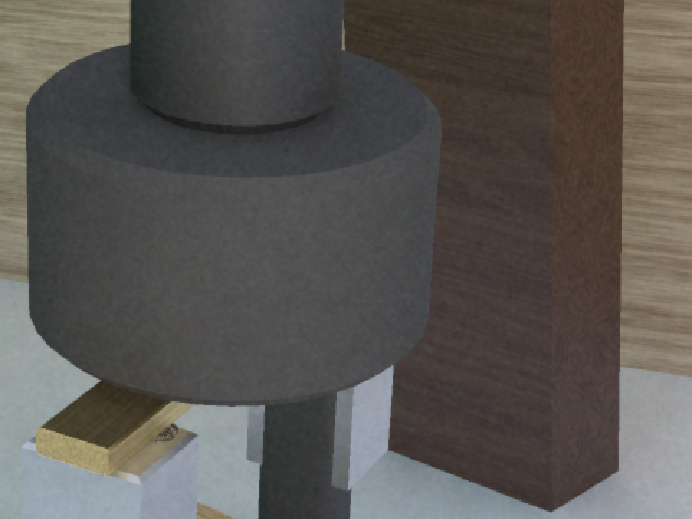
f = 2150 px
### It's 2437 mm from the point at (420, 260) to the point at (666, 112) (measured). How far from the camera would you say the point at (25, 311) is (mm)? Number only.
3236

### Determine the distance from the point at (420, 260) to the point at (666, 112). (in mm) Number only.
2437

